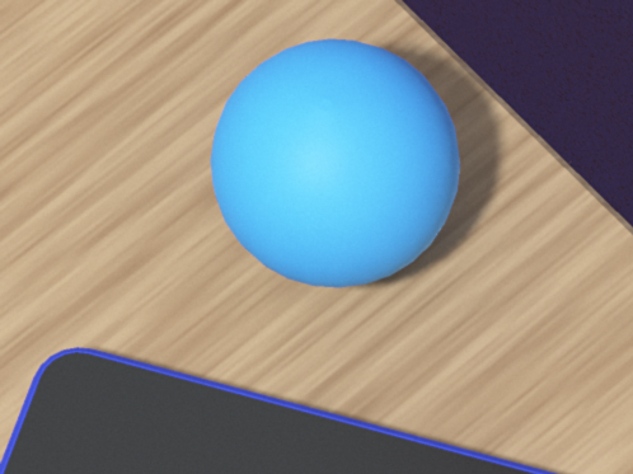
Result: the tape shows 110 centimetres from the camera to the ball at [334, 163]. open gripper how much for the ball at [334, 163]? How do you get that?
Depth: about 110.0 cm (from the question)
Opposite edges: (212, 179), (456, 146)
Span in pixels = sqrt((456 - 212)^2 + (179 - 146)^2) = 246 px
Focal length: about 3610 px
Real span = depth * span in pixels / focal length = 110.0 * 246 / 3610 = 7.5 cm
